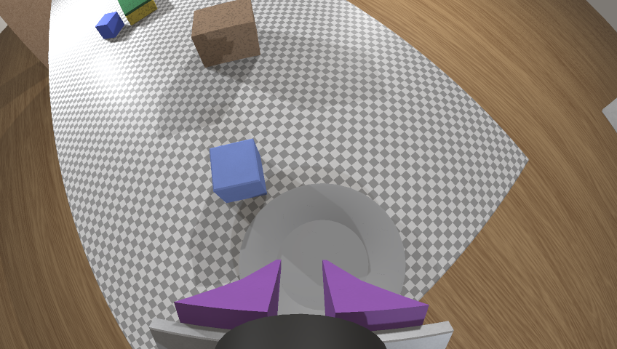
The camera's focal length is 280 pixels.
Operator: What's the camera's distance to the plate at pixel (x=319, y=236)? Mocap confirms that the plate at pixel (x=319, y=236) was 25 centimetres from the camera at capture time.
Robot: 25 centimetres
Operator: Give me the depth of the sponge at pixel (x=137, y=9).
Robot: 36 centimetres
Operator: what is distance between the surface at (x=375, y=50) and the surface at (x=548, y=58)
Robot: 166 centimetres
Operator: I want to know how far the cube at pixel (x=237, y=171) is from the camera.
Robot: 23 centimetres
